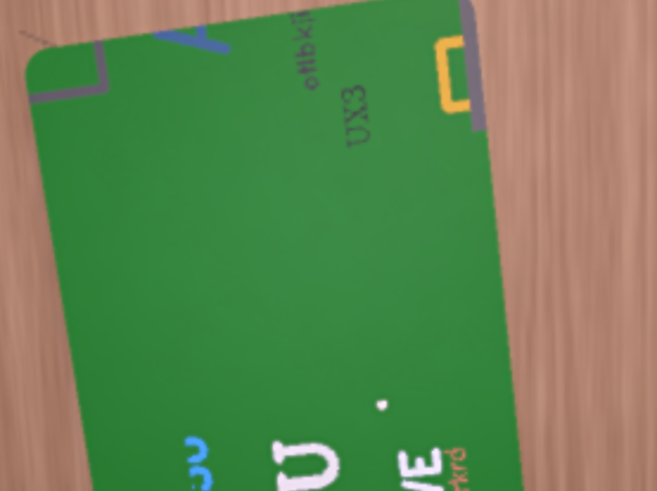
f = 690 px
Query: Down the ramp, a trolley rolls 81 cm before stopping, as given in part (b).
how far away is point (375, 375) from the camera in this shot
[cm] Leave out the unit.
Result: 8.5
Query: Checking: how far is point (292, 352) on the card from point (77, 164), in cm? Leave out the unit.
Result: 3.5
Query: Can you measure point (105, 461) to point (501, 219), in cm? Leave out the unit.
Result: 5.8
